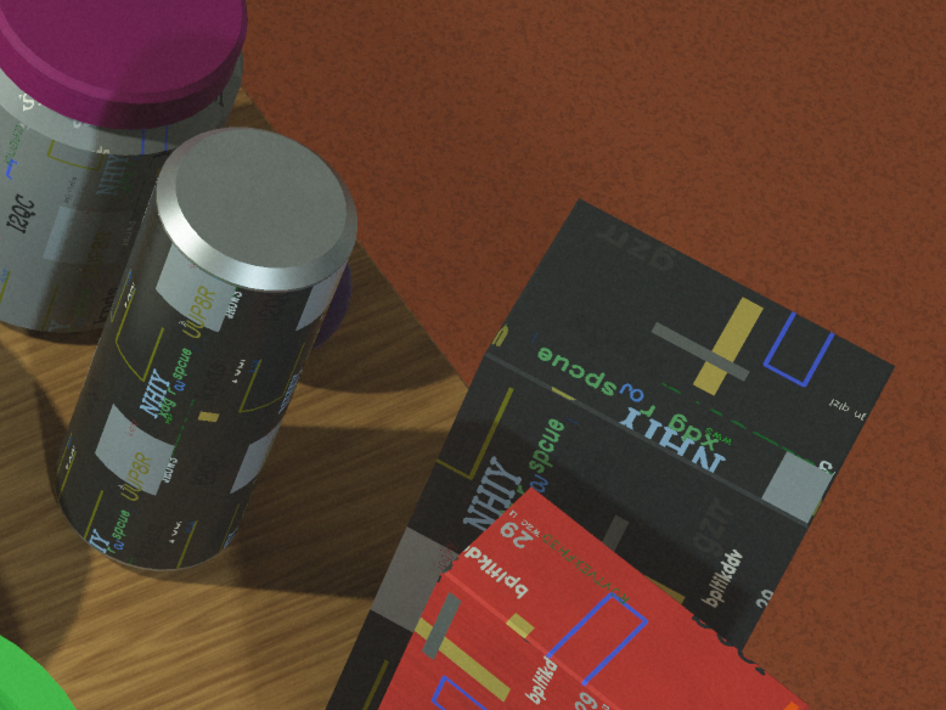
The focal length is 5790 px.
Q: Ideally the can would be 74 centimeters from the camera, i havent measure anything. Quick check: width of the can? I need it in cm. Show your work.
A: Distance: about 150.8 cm
Edges: (110, 312), (295, 386)
Size in the image = sqrt((295 - 110)^2 + (386 - 312)^2) = 199 px
Physical size = distance * size in the image / focal length = 150.8 * 199 / 5790 = 5.2 cm
